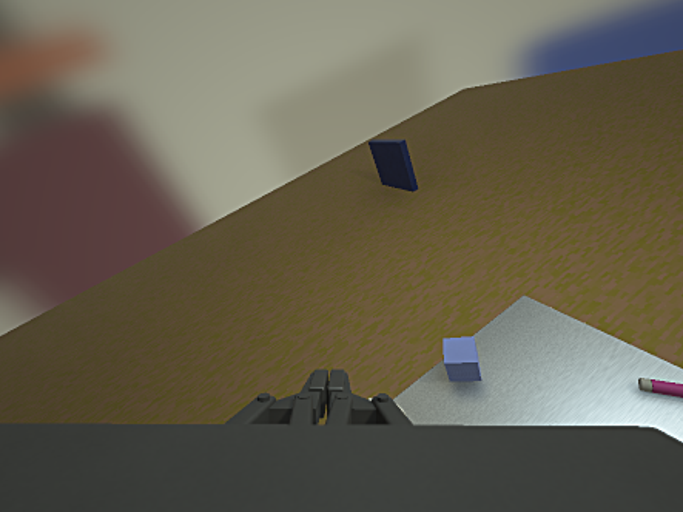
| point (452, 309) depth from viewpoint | 139.4 centimeters. |
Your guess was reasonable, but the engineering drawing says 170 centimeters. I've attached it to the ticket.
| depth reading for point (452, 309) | 170 centimeters. |
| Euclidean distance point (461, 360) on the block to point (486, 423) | 10.3 centimeters. |
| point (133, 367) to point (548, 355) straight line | 291.7 centimeters. |
